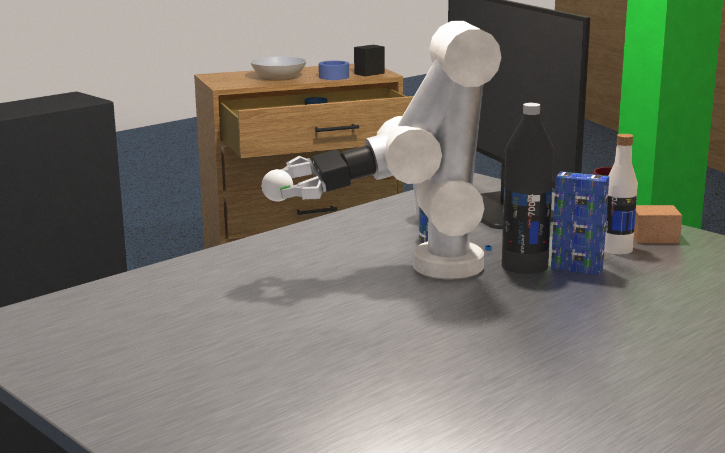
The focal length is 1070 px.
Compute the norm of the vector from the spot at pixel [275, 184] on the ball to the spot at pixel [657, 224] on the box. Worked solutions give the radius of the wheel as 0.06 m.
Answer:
0.79 m
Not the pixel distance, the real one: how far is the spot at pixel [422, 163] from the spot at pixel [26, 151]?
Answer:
1.14 m
